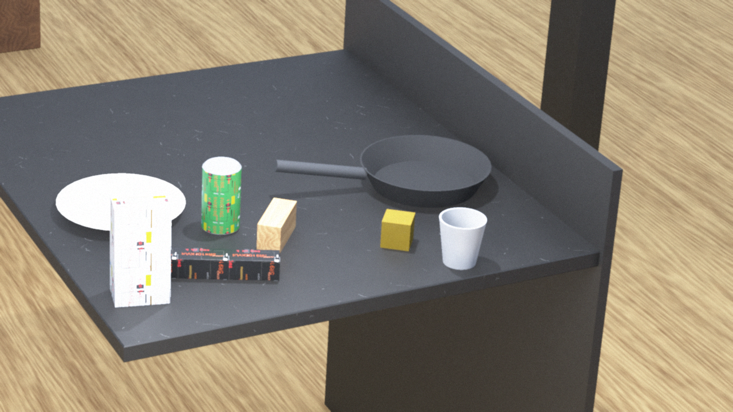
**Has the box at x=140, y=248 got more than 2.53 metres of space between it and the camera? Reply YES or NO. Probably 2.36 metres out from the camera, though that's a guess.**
YES

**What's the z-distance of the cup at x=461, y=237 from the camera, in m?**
around 3.32 metres

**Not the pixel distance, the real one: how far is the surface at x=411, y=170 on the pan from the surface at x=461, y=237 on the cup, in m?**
around 0.4 metres

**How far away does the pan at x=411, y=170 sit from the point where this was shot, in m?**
around 3.69 metres

